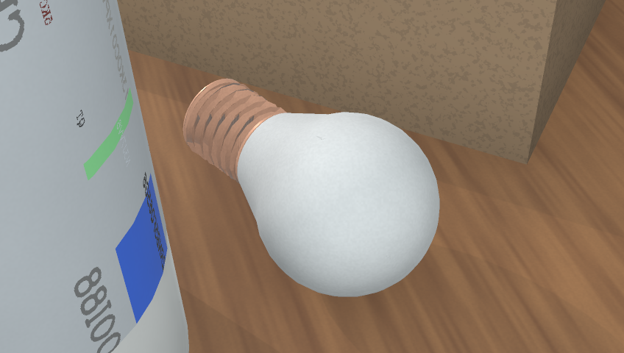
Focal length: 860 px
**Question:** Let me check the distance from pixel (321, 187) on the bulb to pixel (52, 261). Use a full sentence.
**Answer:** The segment joining pixel (321, 187) on the bulb and pixel (52, 261) has a length of 74 mm.

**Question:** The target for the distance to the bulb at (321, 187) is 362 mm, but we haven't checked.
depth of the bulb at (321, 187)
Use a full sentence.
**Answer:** Seen from the camera, the bulb at (321, 187) lies at a depth of 211 mm.

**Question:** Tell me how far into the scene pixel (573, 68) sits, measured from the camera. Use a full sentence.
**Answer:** The distance from the camera to pixel (573, 68) is 317 mm.

